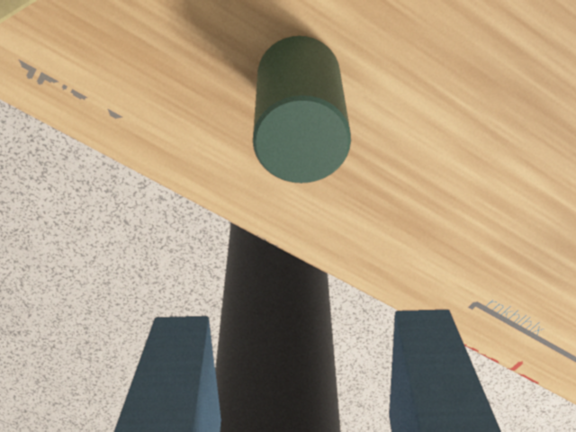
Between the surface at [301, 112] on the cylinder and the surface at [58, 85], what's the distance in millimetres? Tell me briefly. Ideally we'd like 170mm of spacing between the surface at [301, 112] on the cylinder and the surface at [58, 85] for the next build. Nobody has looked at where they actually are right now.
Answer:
Straight line: 95mm.
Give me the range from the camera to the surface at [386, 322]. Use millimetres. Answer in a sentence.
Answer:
The surface at [386, 322] sits about 1464mm away.
